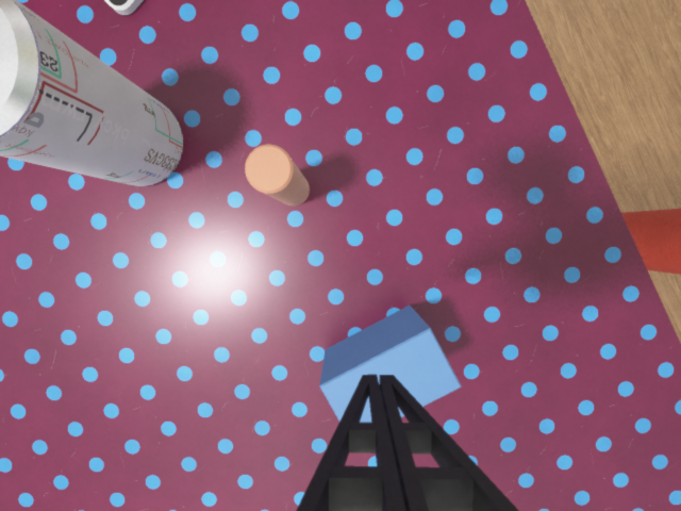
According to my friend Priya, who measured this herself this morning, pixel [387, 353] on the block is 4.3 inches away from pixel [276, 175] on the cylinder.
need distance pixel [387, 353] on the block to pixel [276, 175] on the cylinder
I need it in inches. According to the information above, 4.3 inches.
